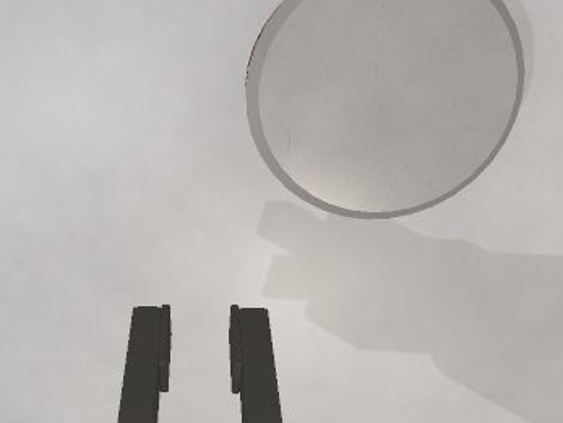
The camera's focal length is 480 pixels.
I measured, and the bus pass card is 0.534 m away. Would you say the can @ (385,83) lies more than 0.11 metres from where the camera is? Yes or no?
Yes
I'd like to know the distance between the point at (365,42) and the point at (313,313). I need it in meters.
Roughly 0.12 metres
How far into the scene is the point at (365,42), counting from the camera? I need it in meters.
Roughly 0.149 metres
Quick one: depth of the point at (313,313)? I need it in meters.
Roughly 0.22 metres
